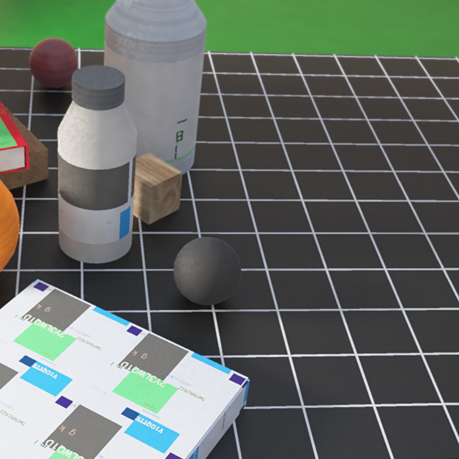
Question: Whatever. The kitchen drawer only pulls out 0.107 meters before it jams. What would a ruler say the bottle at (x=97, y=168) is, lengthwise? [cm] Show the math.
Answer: Distance ≈ 55.0 cm
Edge pixels: (97, 65), (97, 262)
Size in pixels = 262 - 65 = 197 px
Focal length ≈ 920 px
Actual size = distance × size in pixels / focal length = 55.0 × 197 / 920 = 11.8 cm
